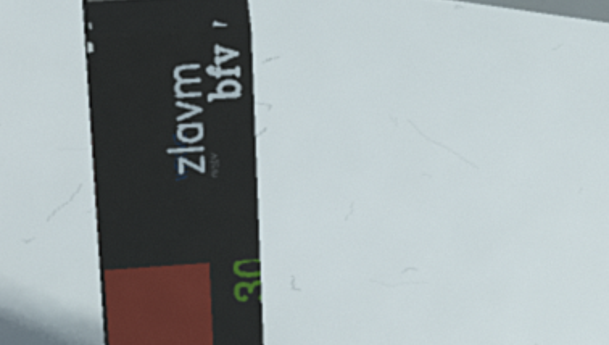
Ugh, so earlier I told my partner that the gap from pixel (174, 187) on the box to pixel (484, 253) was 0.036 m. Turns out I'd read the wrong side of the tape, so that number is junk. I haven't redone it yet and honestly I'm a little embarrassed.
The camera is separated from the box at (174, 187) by 1.225 m.
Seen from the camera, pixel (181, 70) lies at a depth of 1.202 m.
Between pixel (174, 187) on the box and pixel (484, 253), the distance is 0.218 m.
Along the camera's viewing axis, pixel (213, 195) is 1.227 m out.
